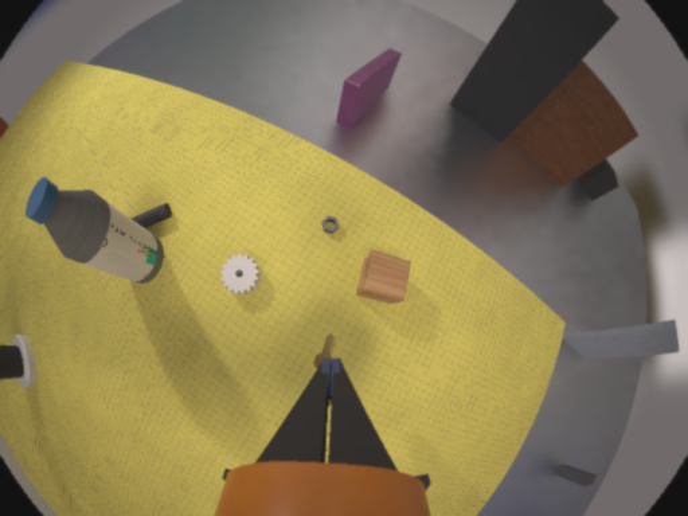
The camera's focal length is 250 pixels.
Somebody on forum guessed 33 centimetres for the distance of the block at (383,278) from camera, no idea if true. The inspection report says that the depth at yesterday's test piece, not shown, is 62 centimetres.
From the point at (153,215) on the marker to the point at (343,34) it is 246 centimetres.
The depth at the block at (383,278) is 22 centimetres.
